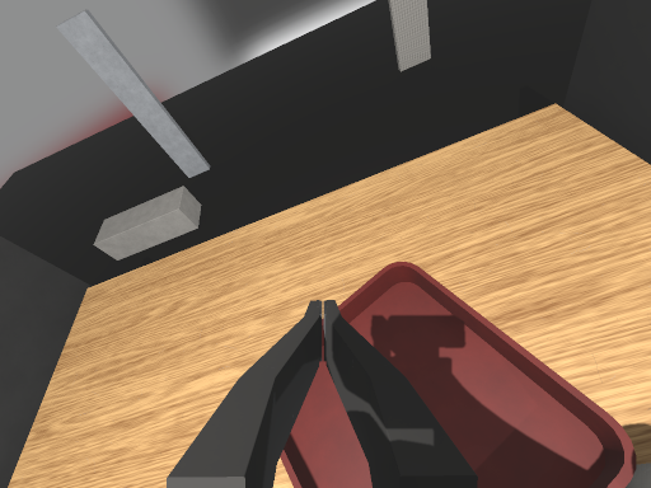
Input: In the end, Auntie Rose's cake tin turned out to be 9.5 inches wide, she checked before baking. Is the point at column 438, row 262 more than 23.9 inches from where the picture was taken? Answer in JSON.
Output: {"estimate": false}
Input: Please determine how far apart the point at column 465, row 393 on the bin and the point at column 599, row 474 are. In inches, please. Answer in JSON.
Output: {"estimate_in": 5.2}
